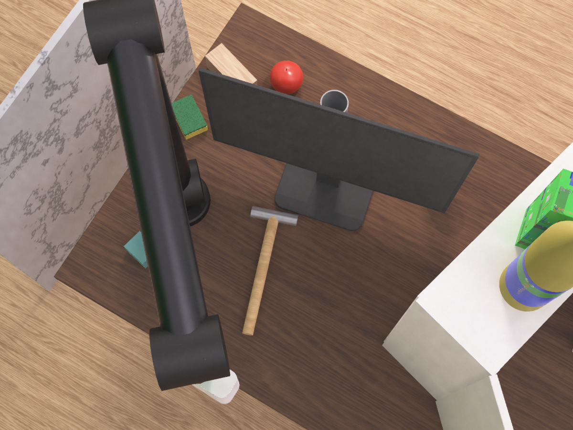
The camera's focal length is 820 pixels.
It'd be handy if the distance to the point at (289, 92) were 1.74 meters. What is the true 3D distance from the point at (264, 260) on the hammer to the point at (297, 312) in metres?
Roughly 0.14 meters
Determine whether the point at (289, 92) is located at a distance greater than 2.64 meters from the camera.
No
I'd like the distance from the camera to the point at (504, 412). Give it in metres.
Roughly 1.32 meters
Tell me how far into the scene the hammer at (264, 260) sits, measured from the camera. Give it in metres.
Roughly 1.89 meters
